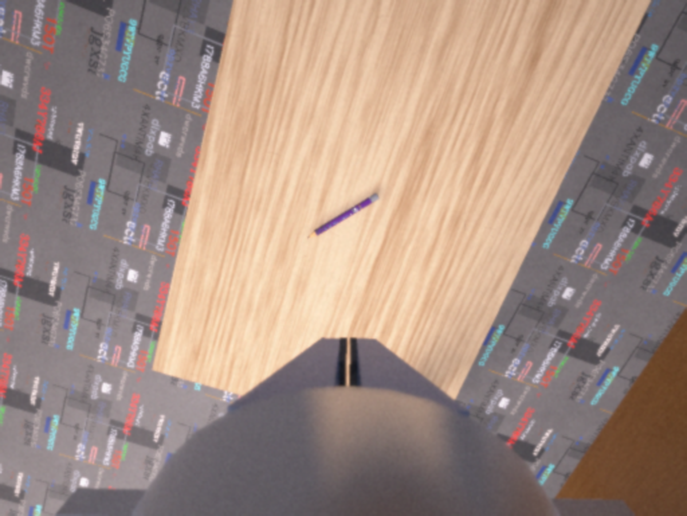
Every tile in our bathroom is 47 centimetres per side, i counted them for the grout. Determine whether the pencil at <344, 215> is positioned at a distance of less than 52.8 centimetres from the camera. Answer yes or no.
Yes.
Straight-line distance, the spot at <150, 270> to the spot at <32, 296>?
15.1 centimetres.
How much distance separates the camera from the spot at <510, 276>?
42.9 centimetres.
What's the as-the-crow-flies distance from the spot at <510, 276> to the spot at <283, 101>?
32.4 centimetres.
